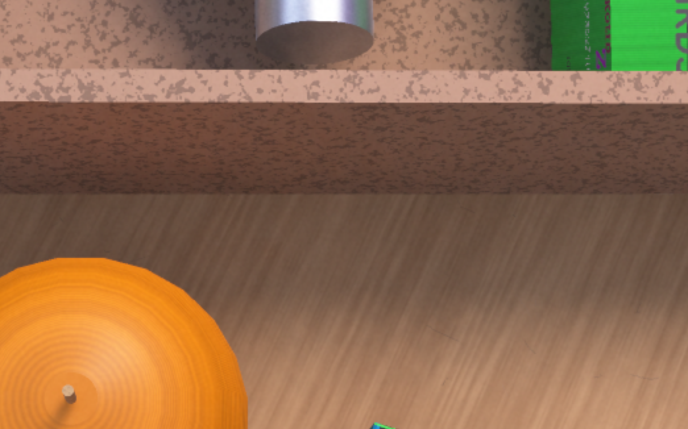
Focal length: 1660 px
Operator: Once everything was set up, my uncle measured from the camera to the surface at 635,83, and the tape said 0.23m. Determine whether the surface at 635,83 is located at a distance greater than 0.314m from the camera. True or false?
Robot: false
